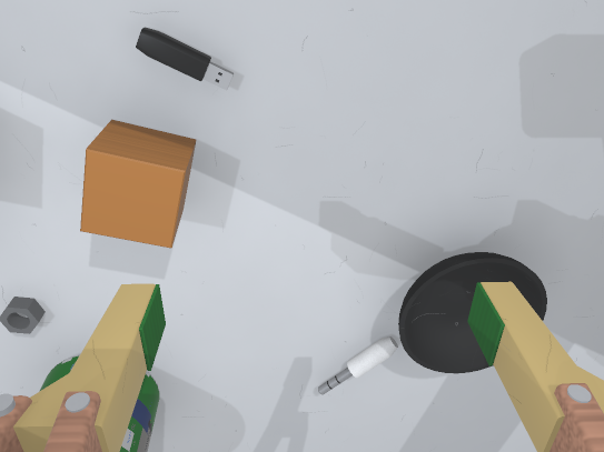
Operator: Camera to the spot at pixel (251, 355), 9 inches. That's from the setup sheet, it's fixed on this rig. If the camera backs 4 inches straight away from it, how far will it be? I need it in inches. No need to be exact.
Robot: That comes to 13 inches.
